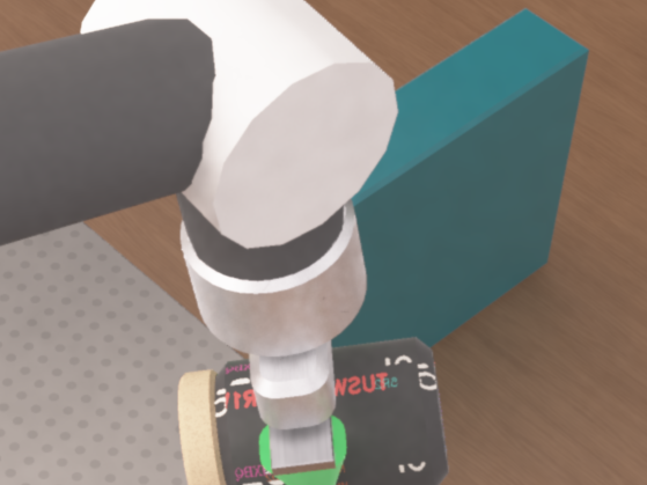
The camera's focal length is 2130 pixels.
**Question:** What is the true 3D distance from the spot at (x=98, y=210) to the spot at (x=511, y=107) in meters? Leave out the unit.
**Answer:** 1.236

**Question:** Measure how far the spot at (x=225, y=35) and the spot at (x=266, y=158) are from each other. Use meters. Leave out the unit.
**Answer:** 0.042

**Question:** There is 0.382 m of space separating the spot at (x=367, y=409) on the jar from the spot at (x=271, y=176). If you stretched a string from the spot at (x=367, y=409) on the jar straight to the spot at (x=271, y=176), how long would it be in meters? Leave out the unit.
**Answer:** 0.382

